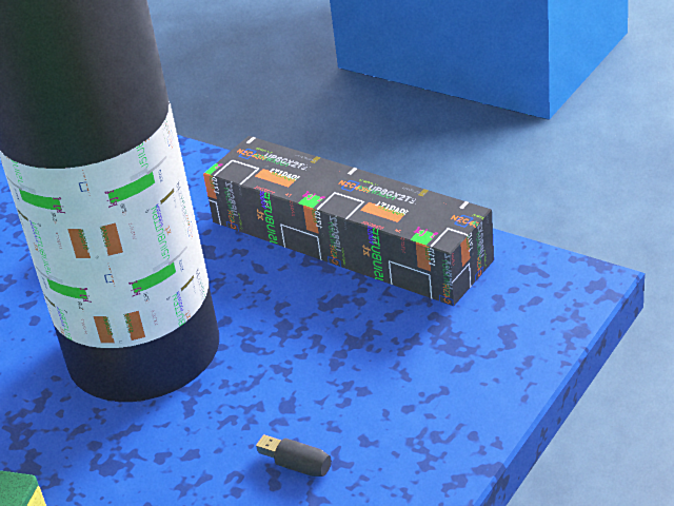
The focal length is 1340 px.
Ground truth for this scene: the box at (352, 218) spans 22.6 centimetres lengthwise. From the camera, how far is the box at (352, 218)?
94.4 centimetres.

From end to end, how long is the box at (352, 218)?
22.6 centimetres.

